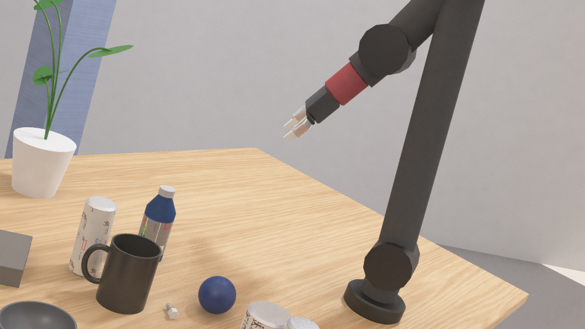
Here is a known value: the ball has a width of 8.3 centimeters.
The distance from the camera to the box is 142.4 centimeters.
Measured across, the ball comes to 8.3 centimeters.
